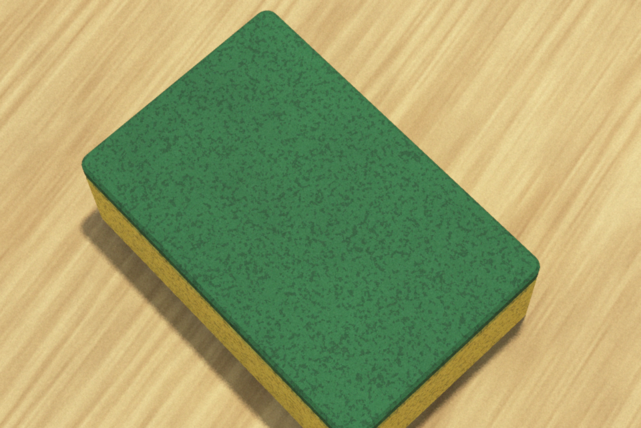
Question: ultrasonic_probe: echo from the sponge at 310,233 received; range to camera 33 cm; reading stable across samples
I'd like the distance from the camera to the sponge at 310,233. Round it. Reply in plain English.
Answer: The range from the camera to the sponge at 310,233 is 33 cm.

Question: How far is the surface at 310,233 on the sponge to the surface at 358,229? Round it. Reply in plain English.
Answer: The vector from the surface at 310,233 on the sponge to the surface at 358,229 has a length of 1 cm.

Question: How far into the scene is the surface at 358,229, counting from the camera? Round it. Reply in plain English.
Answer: The surface at 358,229 is at a depth of 33 cm.

